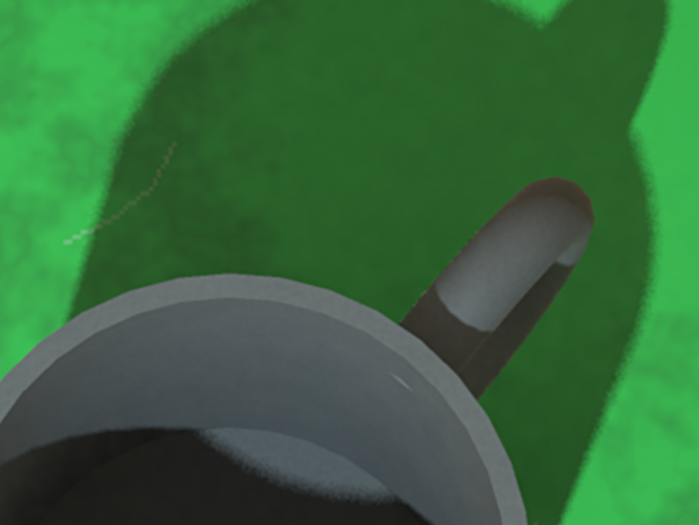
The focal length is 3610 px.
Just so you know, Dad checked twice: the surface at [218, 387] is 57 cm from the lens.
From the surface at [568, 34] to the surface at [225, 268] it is 7 cm.
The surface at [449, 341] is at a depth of 53 cm.
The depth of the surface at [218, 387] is 57 cm.
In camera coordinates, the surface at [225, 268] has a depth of 61 cm.
